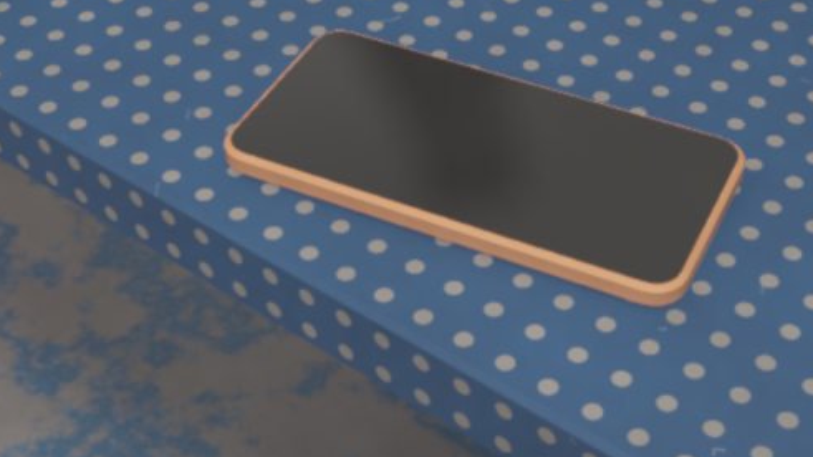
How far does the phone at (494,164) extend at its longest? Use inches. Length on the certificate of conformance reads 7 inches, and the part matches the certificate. 7 inches, going by the figure you gave.
